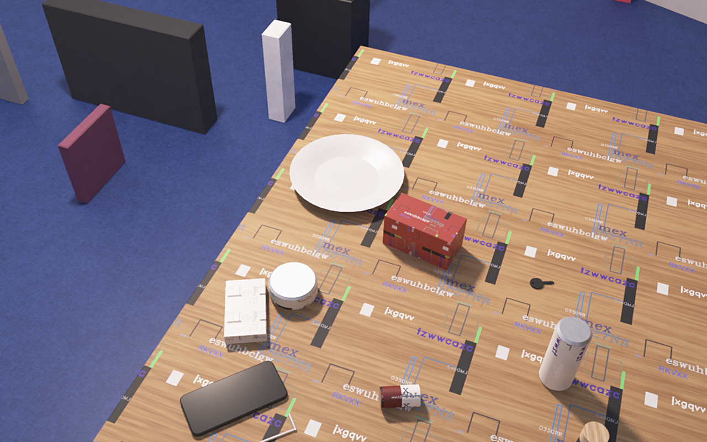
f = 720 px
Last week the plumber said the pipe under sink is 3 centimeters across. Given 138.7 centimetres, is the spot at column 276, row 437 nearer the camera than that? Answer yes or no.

Yes.

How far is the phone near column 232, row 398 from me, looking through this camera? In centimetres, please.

111.8 centimetres.

